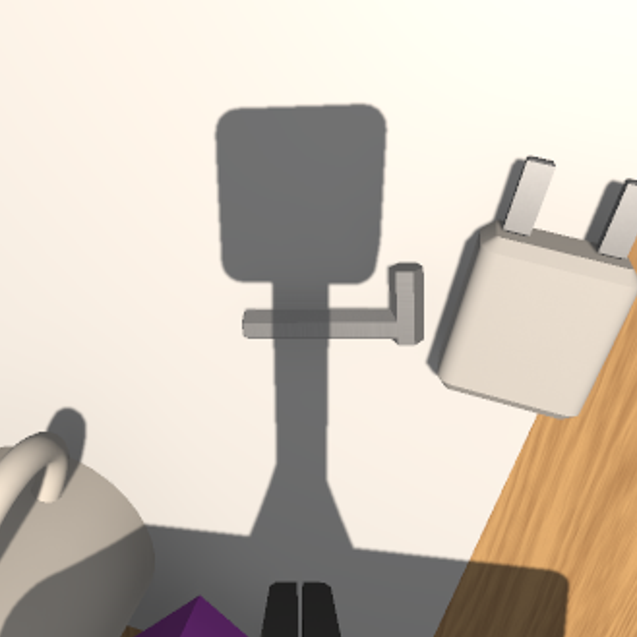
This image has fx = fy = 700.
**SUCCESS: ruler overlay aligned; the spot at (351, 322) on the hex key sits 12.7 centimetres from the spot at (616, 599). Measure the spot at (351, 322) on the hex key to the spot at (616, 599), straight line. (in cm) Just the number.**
12.7

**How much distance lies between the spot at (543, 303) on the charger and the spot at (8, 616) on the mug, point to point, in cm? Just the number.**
16.5

